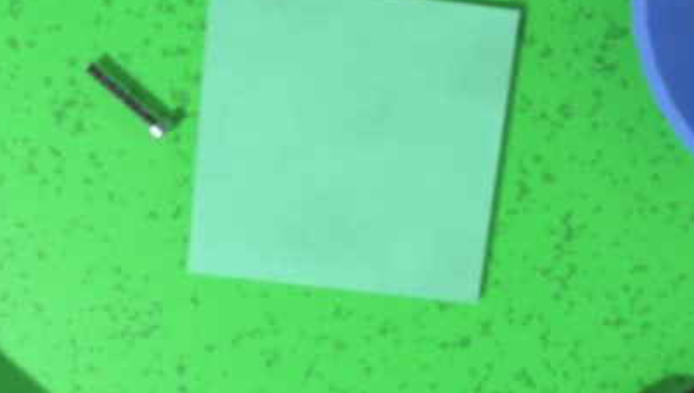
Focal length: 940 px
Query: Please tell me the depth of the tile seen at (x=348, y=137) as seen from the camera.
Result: Roughly 0.23 meters.
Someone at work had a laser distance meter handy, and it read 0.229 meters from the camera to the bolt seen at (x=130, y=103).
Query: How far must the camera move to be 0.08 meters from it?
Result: Going by the figure you gave, it's 0.149 meters.
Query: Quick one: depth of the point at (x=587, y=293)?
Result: The depth is 0.239 meters.
